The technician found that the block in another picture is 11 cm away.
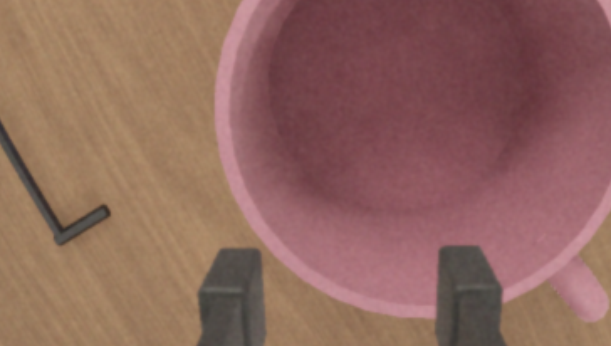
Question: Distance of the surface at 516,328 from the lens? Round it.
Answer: about 23 cm

